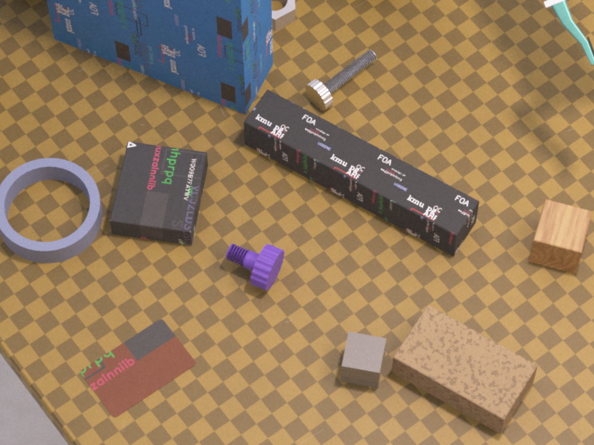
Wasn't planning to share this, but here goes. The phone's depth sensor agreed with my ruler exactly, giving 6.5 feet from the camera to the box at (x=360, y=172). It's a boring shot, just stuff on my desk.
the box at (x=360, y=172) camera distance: 6.5 feet
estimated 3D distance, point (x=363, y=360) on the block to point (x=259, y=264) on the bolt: 0.5 feet
